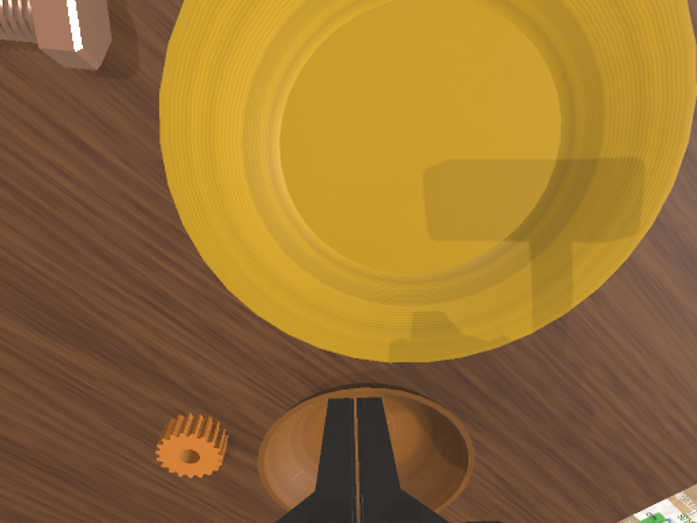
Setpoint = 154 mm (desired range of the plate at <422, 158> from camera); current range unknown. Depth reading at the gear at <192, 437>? approx. 247 mm
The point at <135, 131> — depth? approx. 184 mm
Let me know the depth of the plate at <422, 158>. approx. 186 mm
